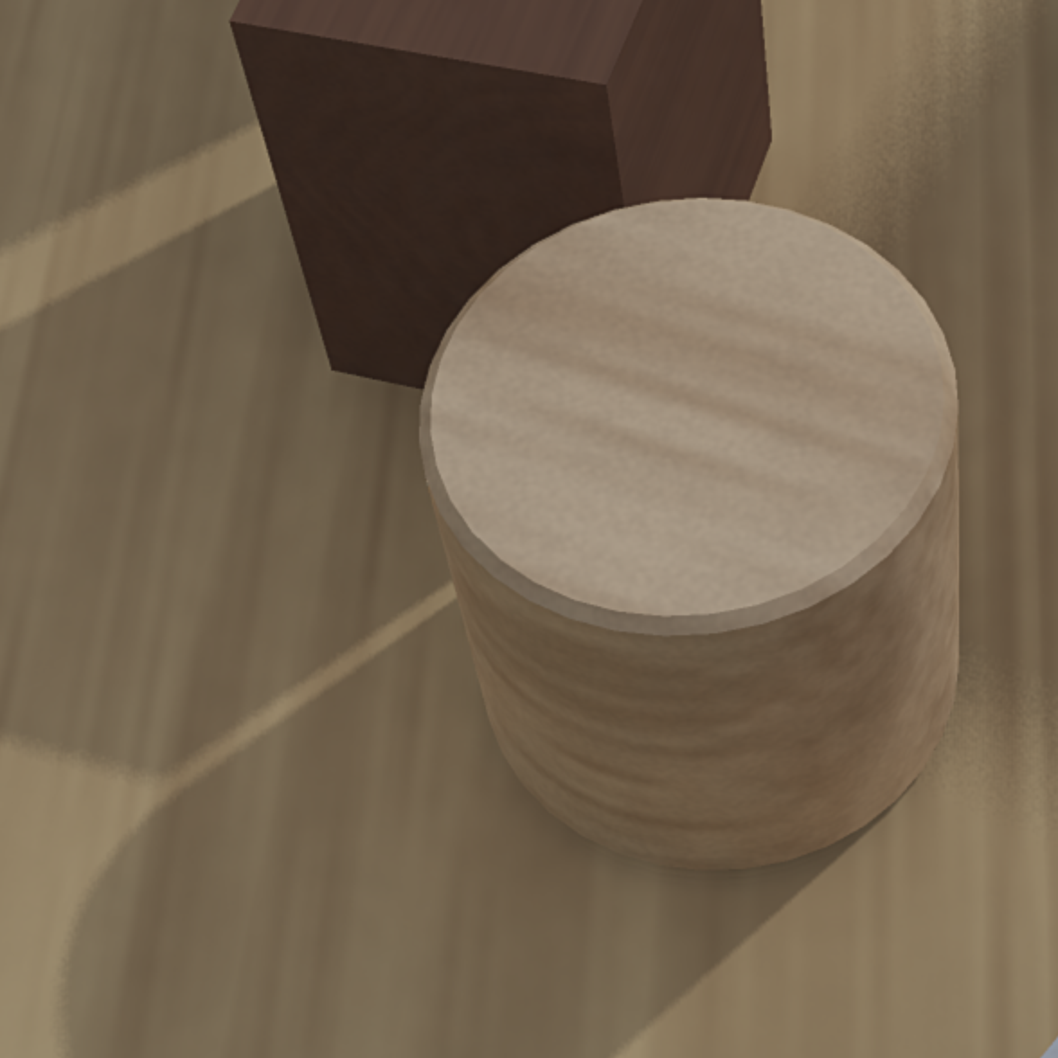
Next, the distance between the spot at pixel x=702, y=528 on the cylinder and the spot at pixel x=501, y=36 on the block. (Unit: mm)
47 millimeters.

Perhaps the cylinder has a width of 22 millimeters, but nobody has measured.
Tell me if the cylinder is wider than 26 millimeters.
Yes.

